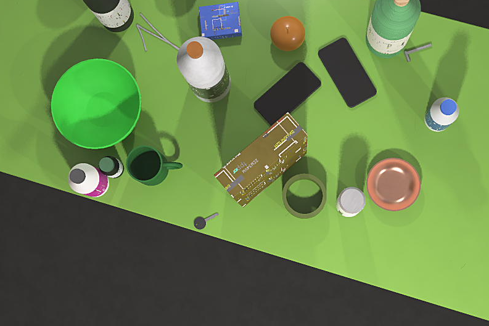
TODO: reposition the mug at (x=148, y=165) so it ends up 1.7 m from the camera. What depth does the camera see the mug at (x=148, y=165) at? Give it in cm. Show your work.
True size ≈ 9.3 cm
Edges: (128, 154), (166, 176)
Size in pixels = sqrt((166 - 128)^2 + (176 - 154)^2) = 44 px
Focal length ≈ 890 px
Depth = focal length * true size / size in pixels = 890 * 9.3 / 44 = 188.1 cm
